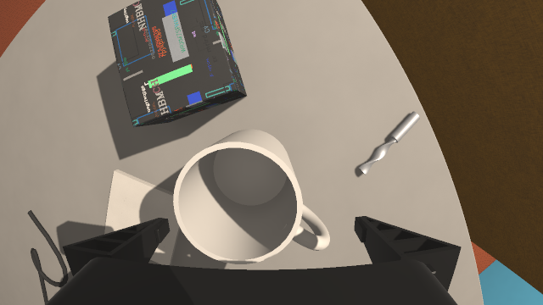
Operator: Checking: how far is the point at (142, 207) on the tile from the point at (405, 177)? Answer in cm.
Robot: 25.3 cm.
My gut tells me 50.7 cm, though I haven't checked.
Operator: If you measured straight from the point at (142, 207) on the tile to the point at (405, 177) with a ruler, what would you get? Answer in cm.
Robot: 25.3 cm.
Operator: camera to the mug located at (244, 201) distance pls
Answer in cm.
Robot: 24 cm.
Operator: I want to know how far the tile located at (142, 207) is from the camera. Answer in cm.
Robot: 23.8 cm.
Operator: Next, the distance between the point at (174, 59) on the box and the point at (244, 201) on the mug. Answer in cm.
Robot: 13.5 cm.
